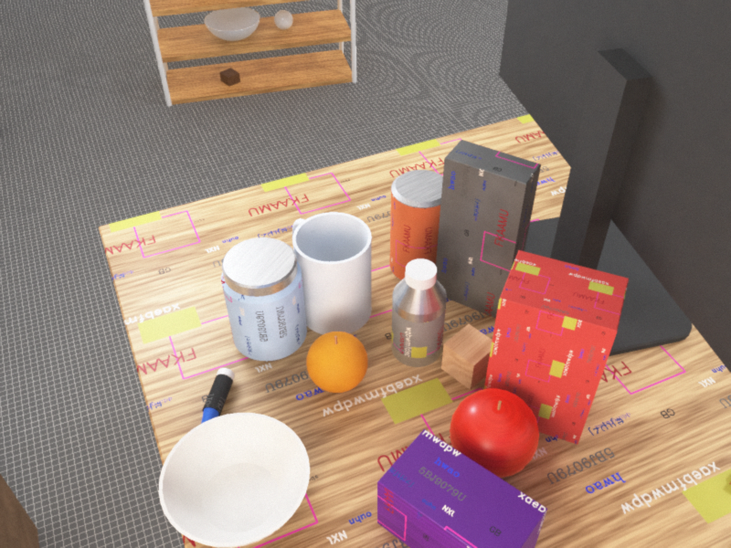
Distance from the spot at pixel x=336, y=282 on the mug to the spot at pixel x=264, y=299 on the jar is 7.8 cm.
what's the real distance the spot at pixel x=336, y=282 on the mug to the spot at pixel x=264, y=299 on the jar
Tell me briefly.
I get 7.8 cm.
